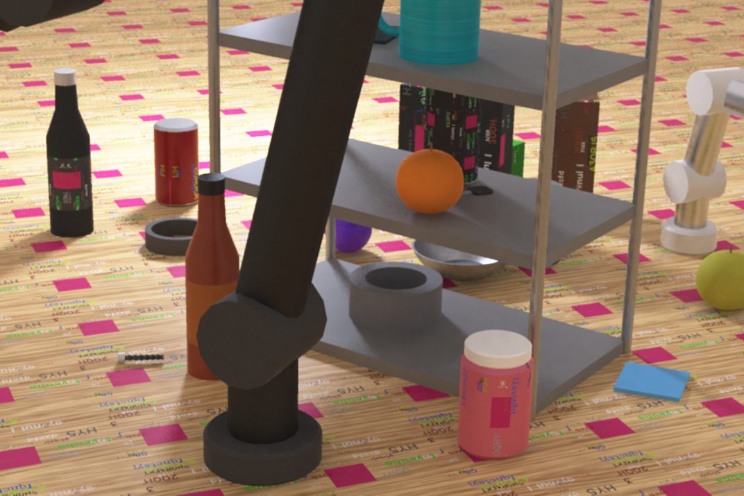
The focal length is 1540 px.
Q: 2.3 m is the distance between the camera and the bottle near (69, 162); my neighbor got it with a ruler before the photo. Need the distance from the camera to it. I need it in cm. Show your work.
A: Distance from the camera = 230.0 cm (from the question)
There's nothing to calculate: the depth is 230.0 cm.
